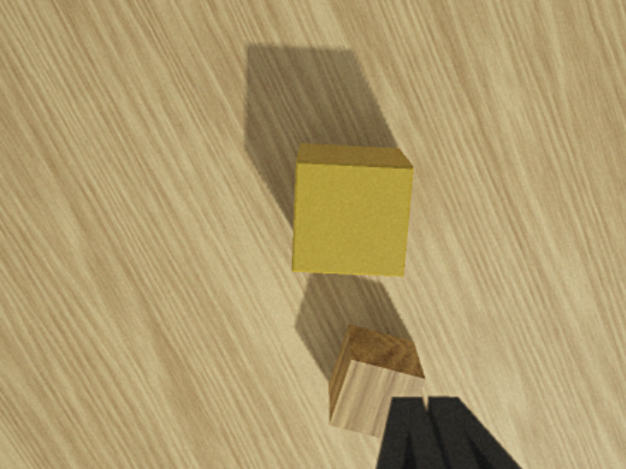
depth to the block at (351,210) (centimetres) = 17.3
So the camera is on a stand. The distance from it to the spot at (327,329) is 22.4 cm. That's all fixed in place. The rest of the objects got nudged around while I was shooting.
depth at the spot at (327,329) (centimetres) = 22.4
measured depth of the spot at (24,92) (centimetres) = 19.8
